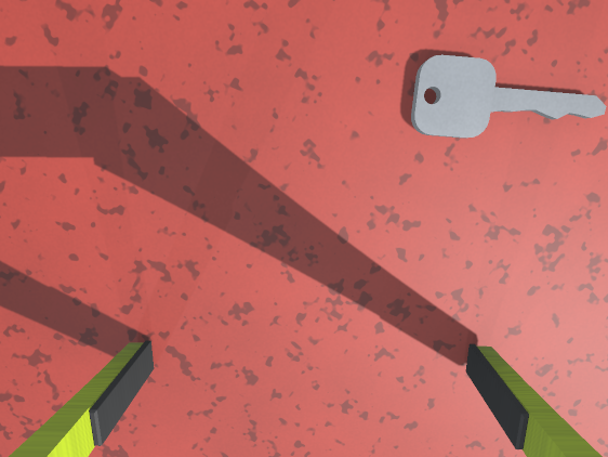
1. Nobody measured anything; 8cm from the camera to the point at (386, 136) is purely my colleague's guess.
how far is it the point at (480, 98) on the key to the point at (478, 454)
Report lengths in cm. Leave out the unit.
10.4
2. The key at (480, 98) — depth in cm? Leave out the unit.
8.3
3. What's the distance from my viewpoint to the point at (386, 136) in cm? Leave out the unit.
8.8
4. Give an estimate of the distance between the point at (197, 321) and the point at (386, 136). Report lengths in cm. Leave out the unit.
7.1
